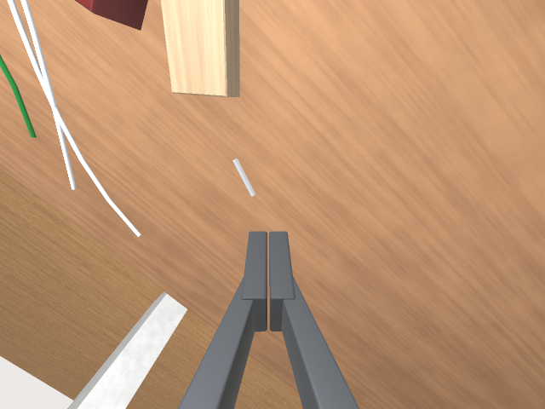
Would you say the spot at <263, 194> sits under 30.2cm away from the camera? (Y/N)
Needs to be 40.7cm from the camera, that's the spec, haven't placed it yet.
Y

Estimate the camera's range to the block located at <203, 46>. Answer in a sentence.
That's 16cm.

